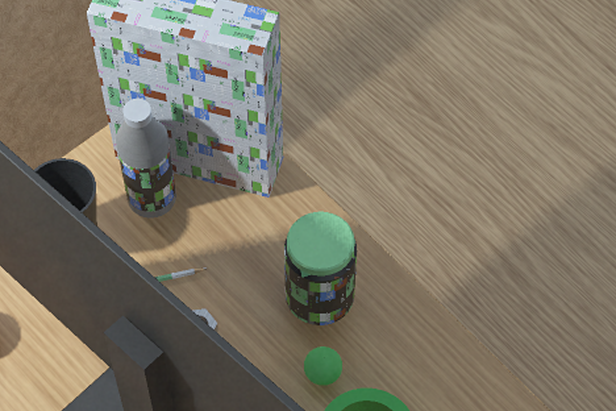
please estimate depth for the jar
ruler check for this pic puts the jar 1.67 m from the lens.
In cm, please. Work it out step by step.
Depth = 167.0 cm (from the question)
So the depth is 167.0 cm.
